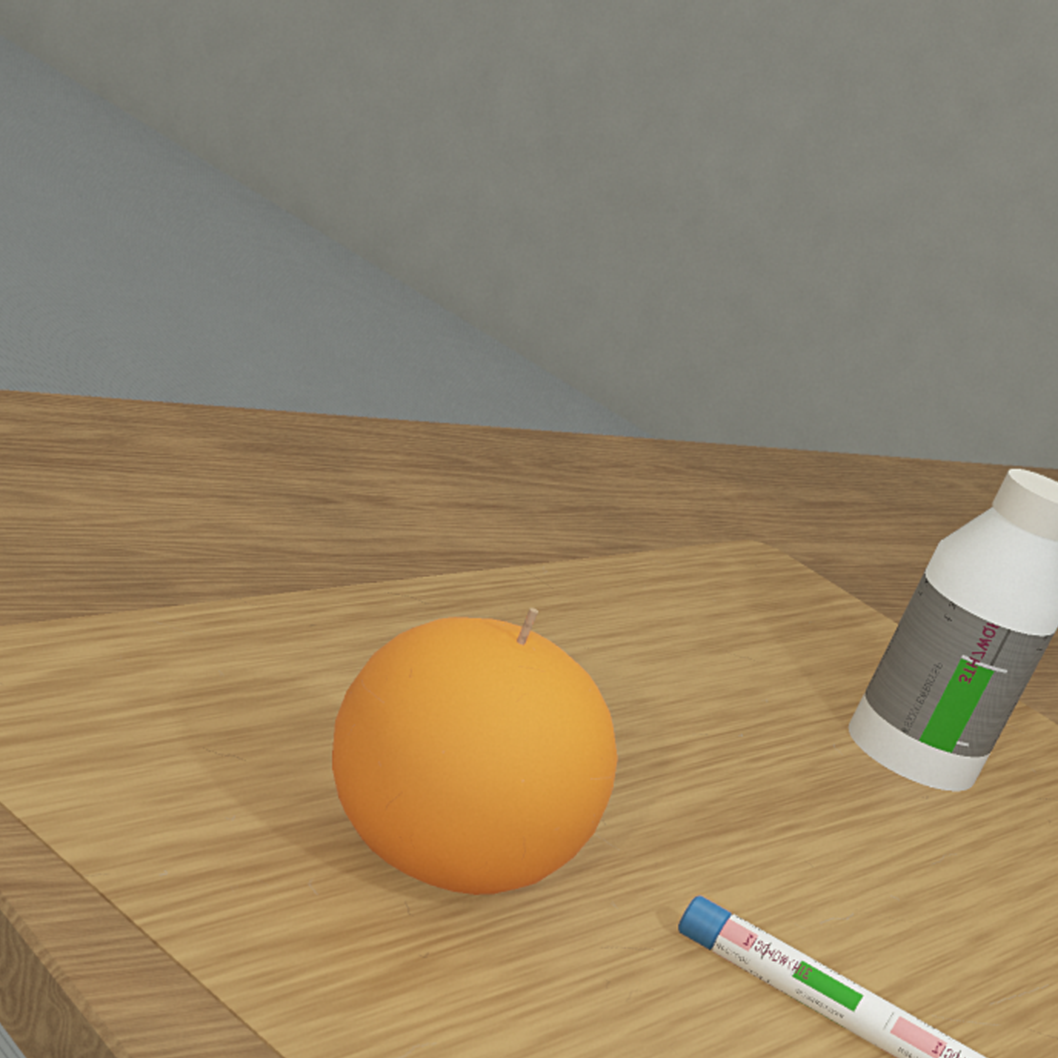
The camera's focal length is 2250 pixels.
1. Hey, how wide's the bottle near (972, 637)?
51 millimetres wide.
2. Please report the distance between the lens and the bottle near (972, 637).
It's about 801 millimetres away.
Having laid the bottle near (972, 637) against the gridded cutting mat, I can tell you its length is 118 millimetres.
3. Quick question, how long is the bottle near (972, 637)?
118 millimetres end to end.
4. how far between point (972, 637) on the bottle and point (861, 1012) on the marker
212 millimetres
